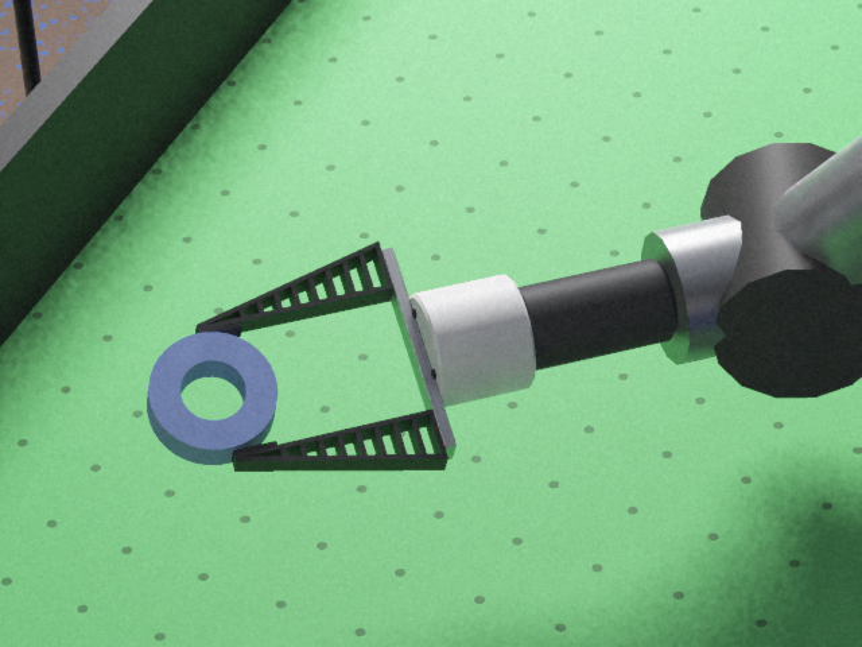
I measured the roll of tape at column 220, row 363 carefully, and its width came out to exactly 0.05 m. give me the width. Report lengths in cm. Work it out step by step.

True size ≈ 5.0 cm (from the question)
No estimate is needed, so the answer is 5.0 cm.
